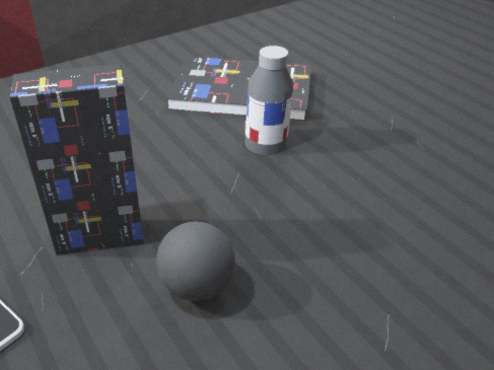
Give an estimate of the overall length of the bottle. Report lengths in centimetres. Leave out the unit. 12.1
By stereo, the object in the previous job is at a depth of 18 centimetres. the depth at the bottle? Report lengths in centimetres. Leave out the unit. 57.9
